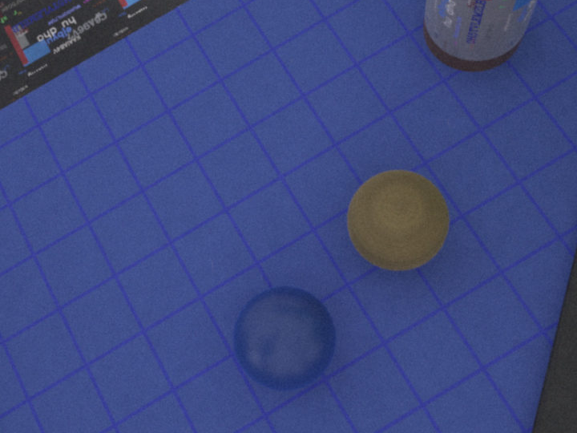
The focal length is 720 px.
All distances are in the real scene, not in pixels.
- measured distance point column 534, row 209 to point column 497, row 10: 11.8 cm.
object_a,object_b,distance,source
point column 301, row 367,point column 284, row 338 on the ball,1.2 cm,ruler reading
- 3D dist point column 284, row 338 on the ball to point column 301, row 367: 1.2 cm.
